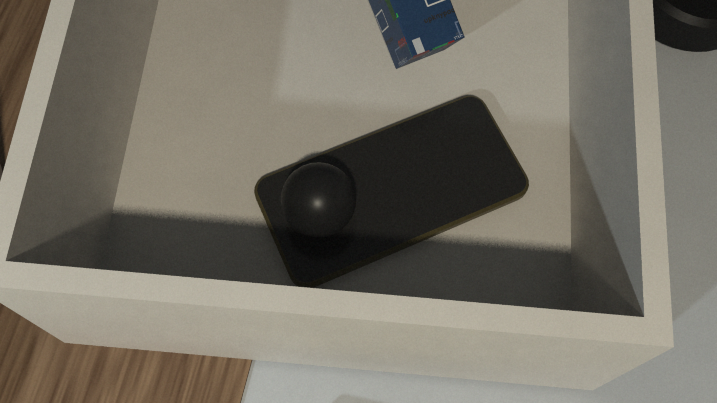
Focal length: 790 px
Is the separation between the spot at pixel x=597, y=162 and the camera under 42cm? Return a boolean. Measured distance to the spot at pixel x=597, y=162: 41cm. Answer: True
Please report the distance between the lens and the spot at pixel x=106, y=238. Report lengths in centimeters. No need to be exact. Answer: Approximately 45cm
